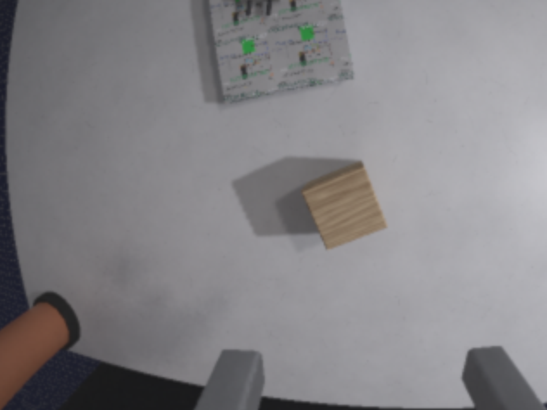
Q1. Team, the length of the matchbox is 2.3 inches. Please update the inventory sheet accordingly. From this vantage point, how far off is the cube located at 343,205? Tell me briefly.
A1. Its depth is about 11.3 inches.

